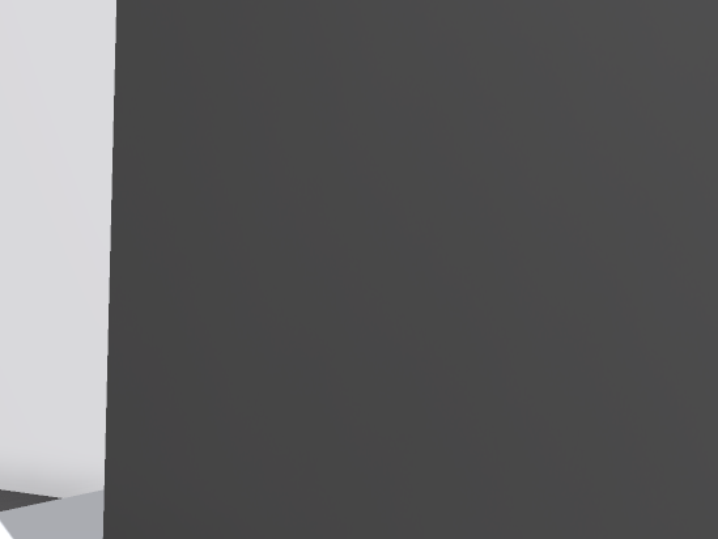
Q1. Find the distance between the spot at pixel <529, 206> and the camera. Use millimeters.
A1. 695 mm

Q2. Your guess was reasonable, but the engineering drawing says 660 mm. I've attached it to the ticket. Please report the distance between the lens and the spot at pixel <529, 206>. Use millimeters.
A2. 660 mm

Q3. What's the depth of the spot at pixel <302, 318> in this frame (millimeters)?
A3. 715 mm

